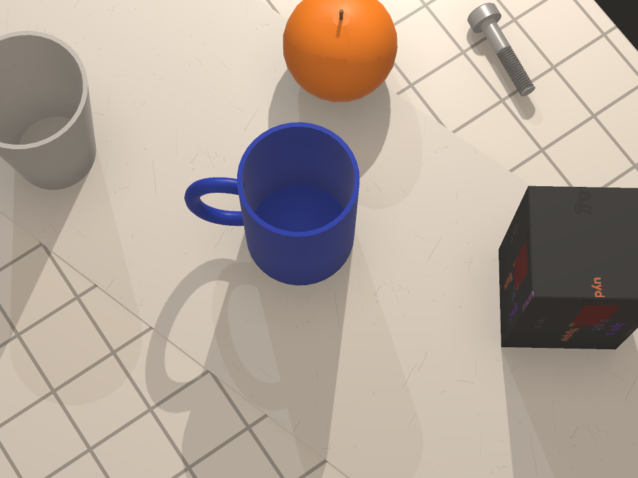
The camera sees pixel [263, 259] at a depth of 796 millimetres.
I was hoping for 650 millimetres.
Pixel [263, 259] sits 796 millimetres from the camera.
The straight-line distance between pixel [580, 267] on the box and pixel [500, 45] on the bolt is 226 millimetres.
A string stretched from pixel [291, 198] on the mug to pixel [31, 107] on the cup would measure 191 millimetres.
